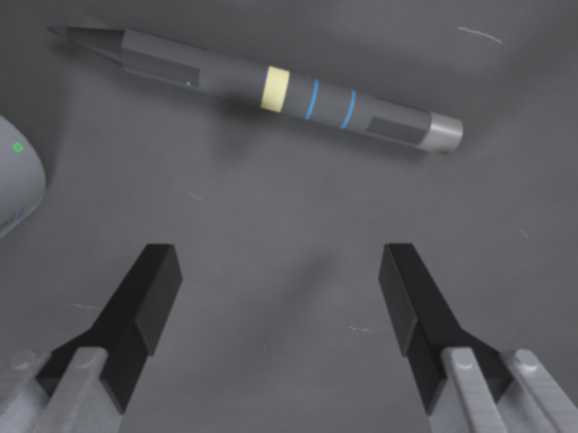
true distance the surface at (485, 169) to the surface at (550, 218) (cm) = 5
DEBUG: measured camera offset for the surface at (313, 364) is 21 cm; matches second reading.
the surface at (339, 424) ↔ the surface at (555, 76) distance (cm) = 26
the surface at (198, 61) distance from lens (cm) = 10
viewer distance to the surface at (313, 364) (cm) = 21
